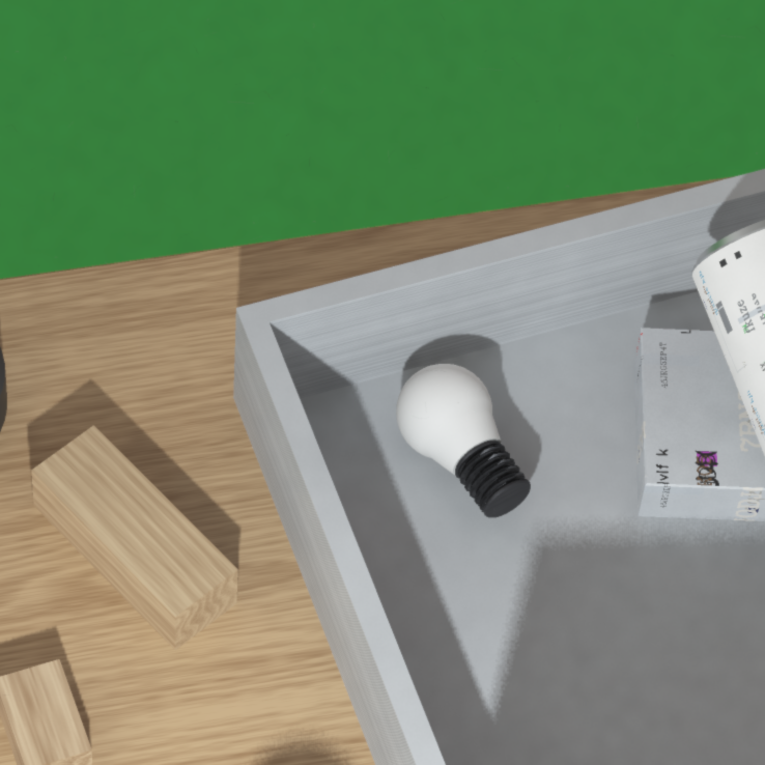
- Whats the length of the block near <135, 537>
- 0.1 meters
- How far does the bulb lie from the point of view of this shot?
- 1.58 meters
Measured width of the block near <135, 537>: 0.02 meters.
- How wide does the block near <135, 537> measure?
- 0.02 meters
